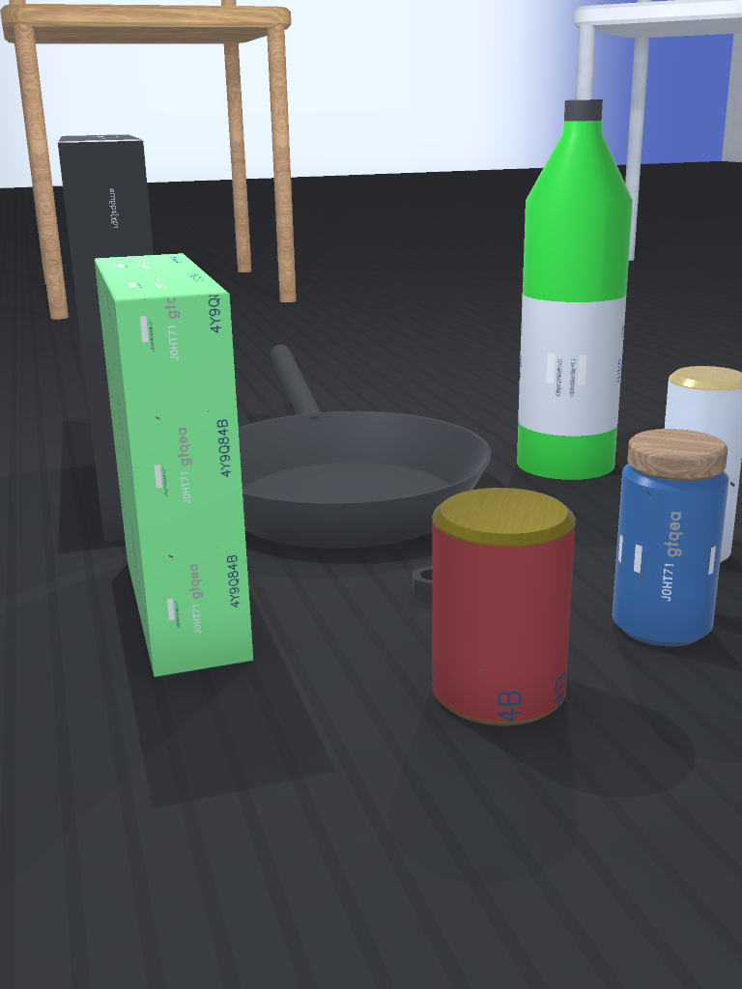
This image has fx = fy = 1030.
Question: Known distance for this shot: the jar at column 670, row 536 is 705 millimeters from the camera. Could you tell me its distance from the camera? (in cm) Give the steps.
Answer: Depth ≈ 70.5 cm (as stated)
There's nothing to calculate: the depth is 70.5 cm.
